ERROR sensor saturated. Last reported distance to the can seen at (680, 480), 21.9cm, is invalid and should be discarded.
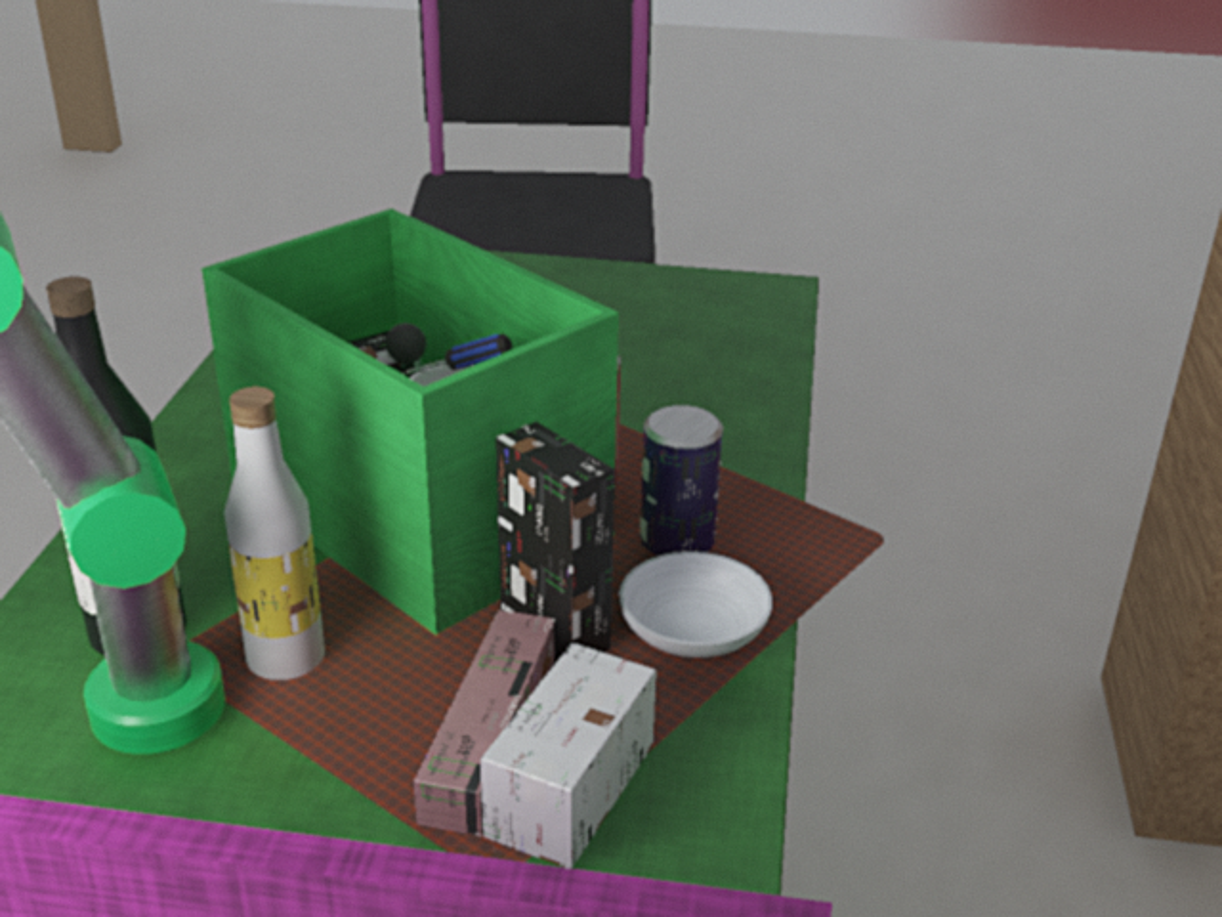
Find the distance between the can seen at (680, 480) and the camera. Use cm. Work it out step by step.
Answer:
Physical span ≈ 6.4 cm
Endpoints: (641, 480), (718, 483)
Span in pixels = sqrt((718 - 641)^2 + (483 - 480)^2) = 77 px
Focal length ≈ 1420 px
Depth = focal length * physical span / span in pixels = 1420 * 6.4 / 77 = 118.0 cm
